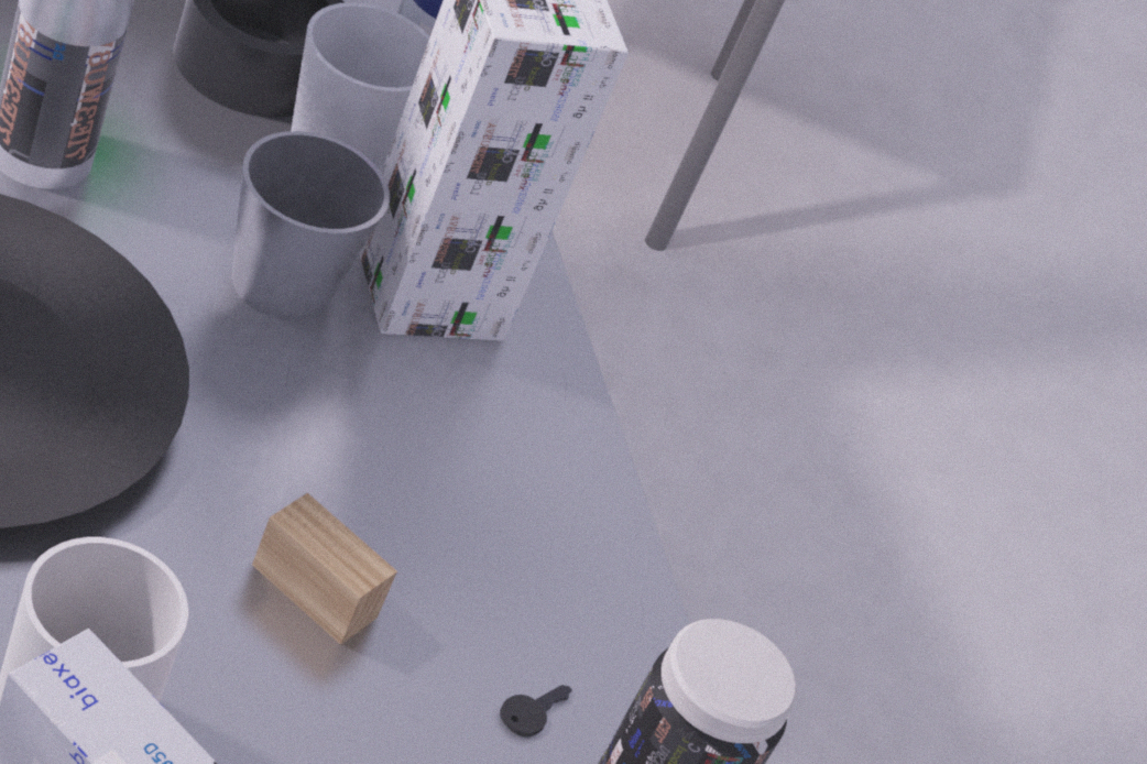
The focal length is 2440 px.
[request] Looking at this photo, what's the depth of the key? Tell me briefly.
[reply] Roughly 1182 millimetres.
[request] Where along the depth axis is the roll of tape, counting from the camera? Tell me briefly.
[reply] Roughly 1432 millimetres from the viewpoint.
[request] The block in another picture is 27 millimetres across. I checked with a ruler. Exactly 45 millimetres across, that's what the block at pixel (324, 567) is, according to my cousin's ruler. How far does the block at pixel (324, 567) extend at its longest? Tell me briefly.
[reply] It's 71 millimetres long.
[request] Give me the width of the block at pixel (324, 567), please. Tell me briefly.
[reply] 45 millimetres
